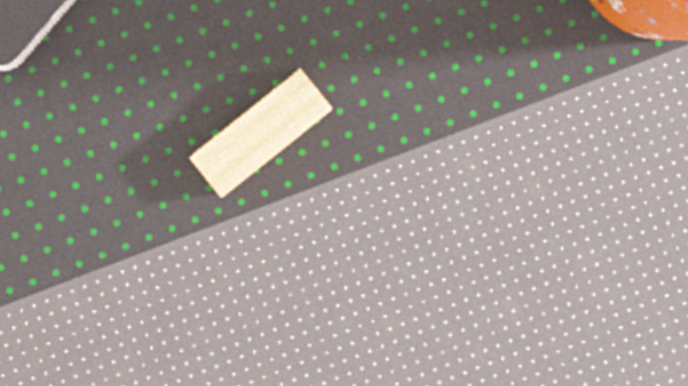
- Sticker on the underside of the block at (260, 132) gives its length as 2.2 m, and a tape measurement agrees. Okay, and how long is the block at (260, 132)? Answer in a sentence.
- 2.2 m can't be right. It looks like about 2.2 inches.
